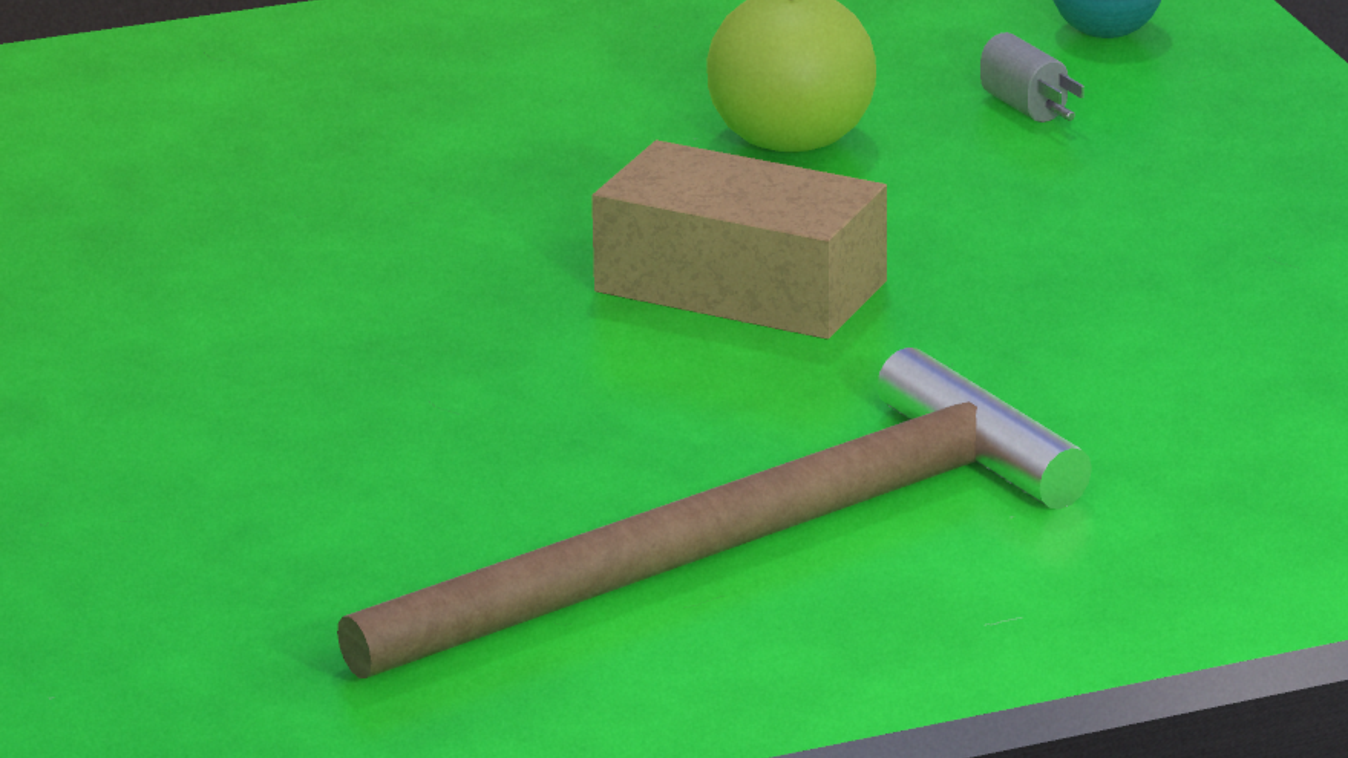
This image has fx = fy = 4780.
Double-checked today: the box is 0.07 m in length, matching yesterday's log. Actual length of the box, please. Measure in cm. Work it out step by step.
True size ≈ 7.0 cm (given)
Answer: 7.0 cm
